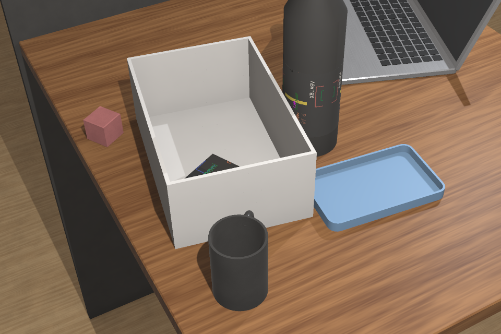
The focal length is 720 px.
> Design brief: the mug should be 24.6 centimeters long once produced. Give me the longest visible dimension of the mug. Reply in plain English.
Roughly 12.1 centimeters.
